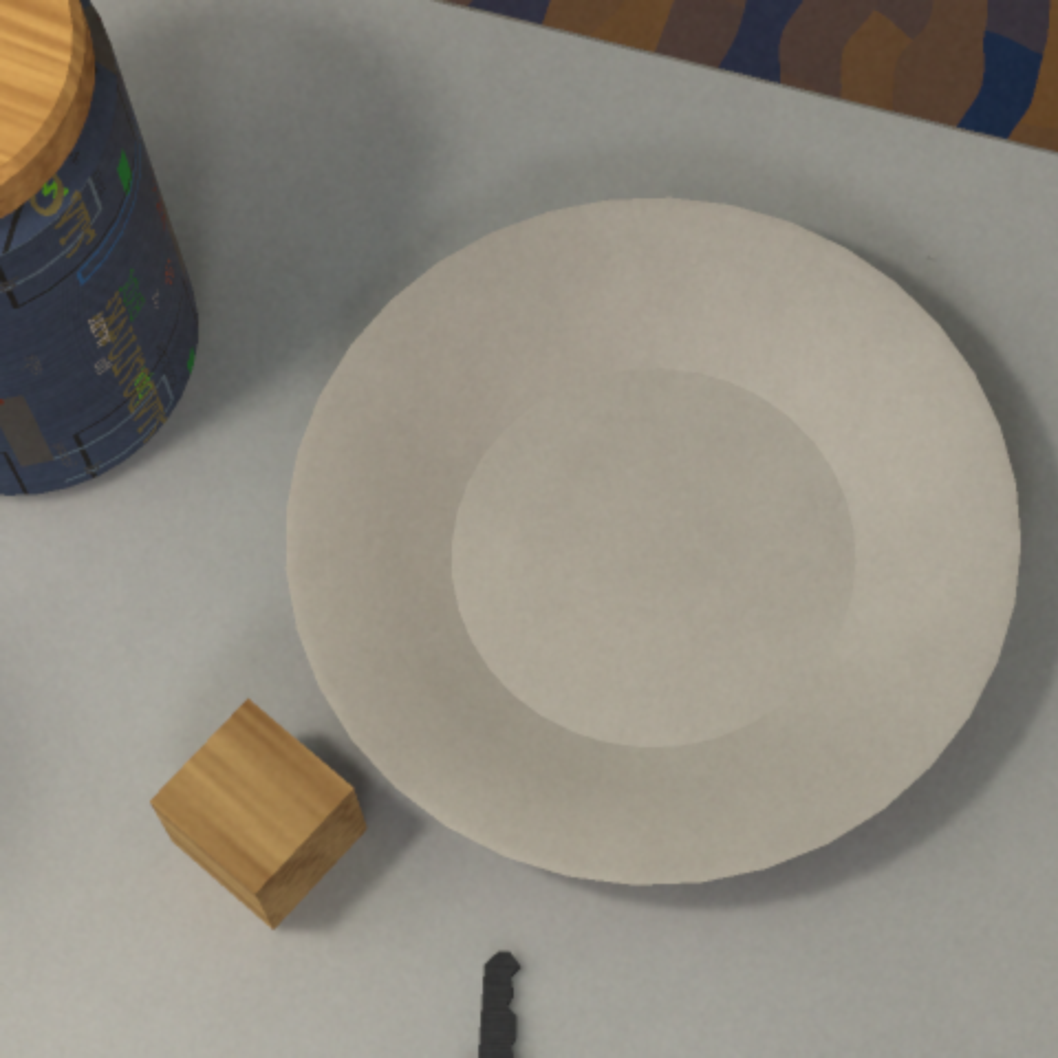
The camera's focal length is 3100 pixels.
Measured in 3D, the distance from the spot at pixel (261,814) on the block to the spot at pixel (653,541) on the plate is 4 inches.
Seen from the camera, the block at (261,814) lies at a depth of 25 inches.
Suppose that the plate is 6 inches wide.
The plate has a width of 6 inches.
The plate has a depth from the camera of 26 inches.
